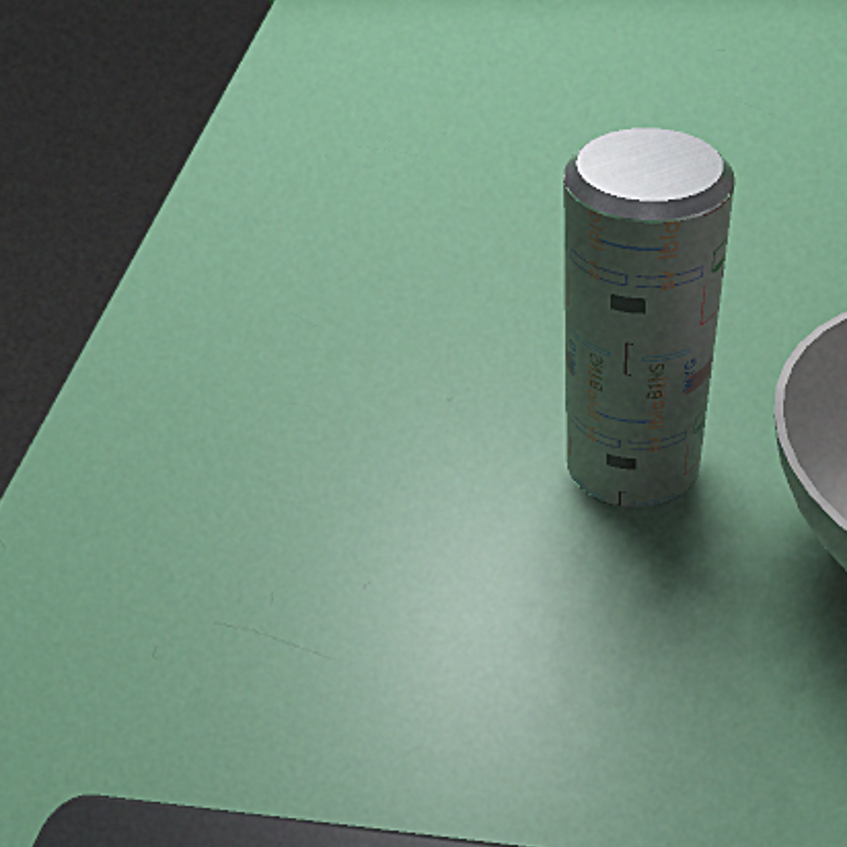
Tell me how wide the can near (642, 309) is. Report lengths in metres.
0.05
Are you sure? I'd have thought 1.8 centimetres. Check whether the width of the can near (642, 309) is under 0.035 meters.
no
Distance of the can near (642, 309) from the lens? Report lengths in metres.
0.312
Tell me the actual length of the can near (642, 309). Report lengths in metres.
0.137
